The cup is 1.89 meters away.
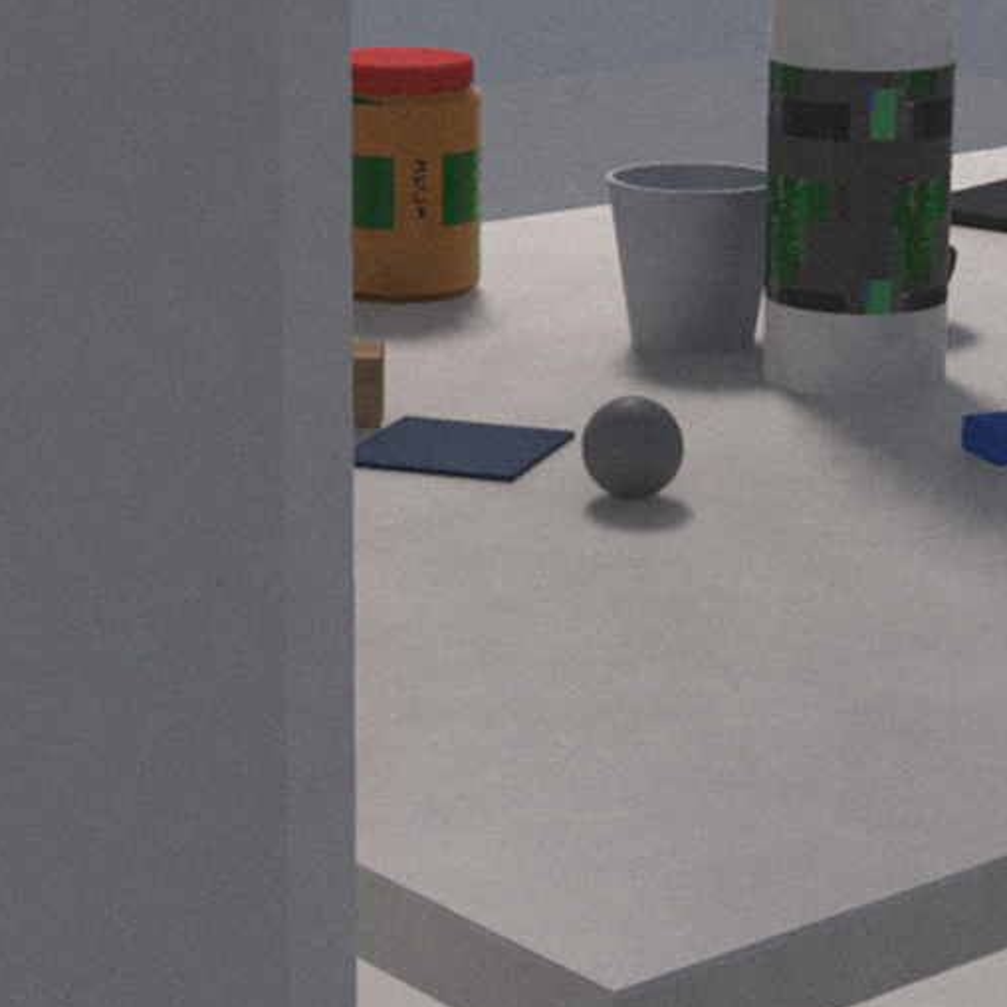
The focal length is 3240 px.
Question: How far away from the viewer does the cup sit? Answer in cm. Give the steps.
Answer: Distance from the camera = 189.0 cm (from the question)
No estimate is needed, so the answer is 189.0 cm.
